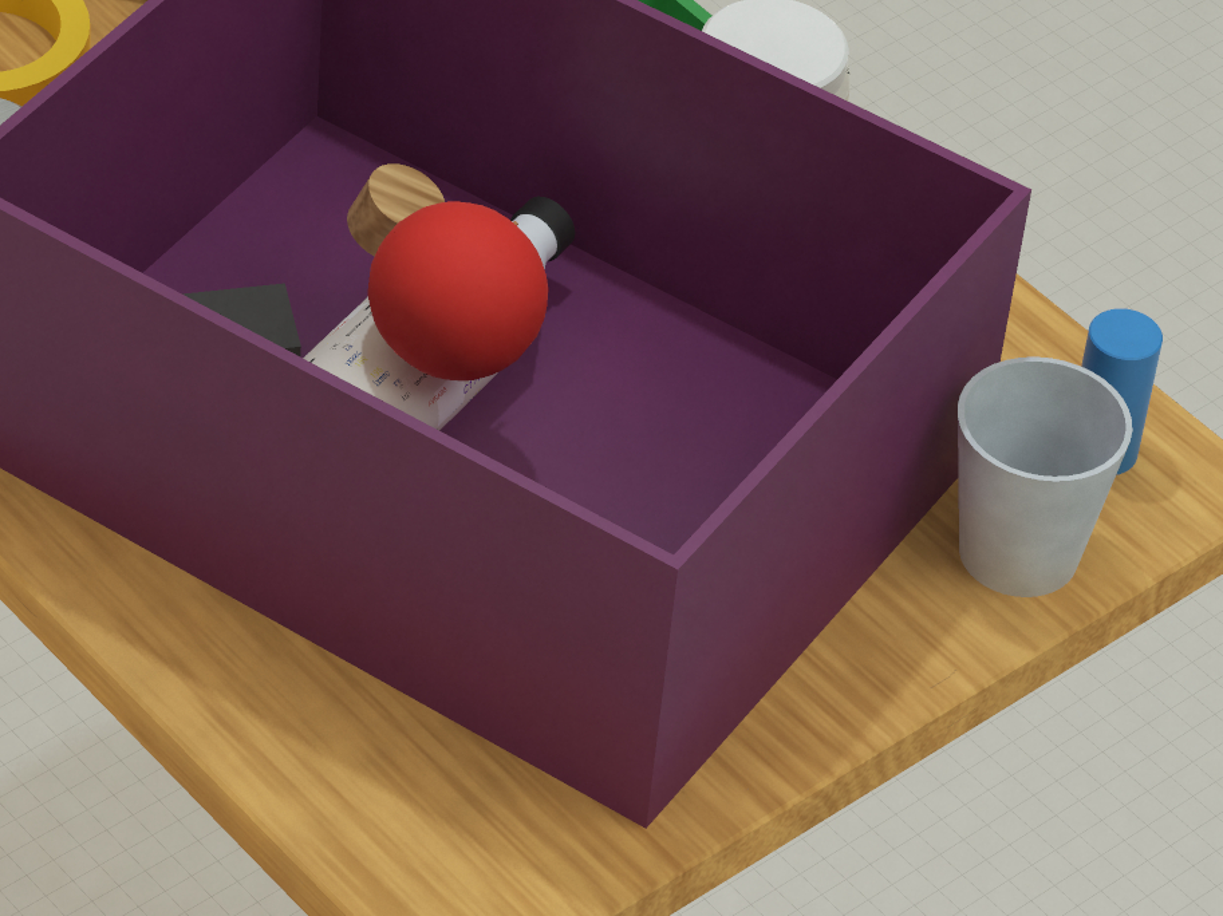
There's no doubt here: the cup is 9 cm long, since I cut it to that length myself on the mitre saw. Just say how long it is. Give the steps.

Real size ≈ 9.0 cm (your figure)
So the length is 9.0 cm.
